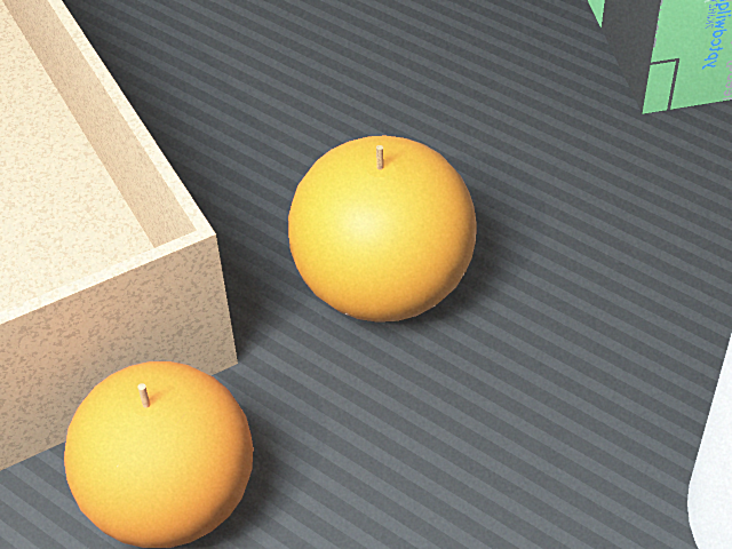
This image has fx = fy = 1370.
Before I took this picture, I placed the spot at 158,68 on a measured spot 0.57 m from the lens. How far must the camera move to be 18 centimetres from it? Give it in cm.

39 centimetres

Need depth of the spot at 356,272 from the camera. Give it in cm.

44.2 centimetres

